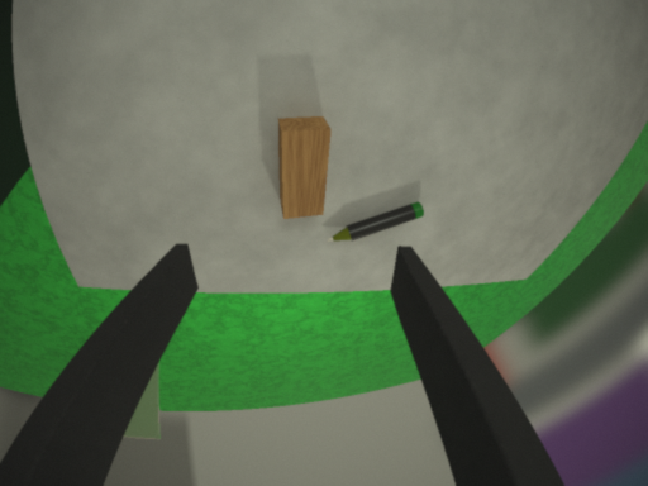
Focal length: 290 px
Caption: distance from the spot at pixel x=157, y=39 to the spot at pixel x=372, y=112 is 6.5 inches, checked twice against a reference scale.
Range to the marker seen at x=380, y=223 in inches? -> About 11.3 inches
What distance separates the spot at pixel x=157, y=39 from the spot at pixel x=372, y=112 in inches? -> 6.5 inches
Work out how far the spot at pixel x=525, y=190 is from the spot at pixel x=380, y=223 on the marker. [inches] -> About 9 inches
